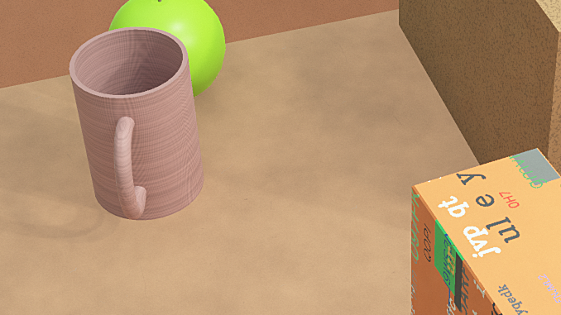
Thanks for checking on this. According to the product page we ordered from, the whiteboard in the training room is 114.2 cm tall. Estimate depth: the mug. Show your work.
True size ~ 6.9 cm
Edges: (83, 134), (195, 112)
Apparent size = sqrt((195 - 83)**2 + (134 - 112)**2) = 114 px
Focal length ~ 1350 px
Distance from the camera = focal length * true size / apparent size = 1350 * 6.9 / 114 = 81.7 cm
